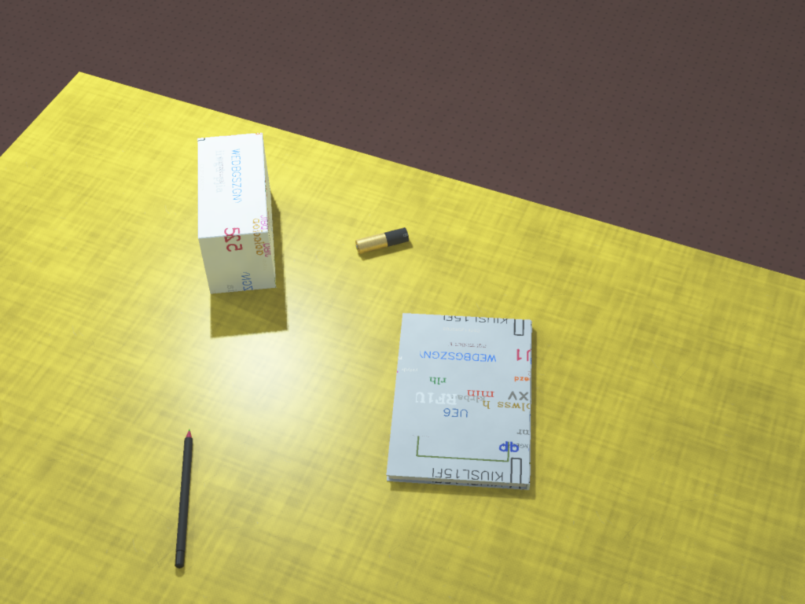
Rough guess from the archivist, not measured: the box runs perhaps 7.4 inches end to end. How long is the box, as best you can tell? ~5.9 inches.
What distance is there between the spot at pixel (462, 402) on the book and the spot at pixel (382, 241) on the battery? ~7.8 inches.
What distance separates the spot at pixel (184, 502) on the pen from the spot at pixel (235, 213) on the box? ~10.4 inches.
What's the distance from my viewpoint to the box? ~41.2 inches.
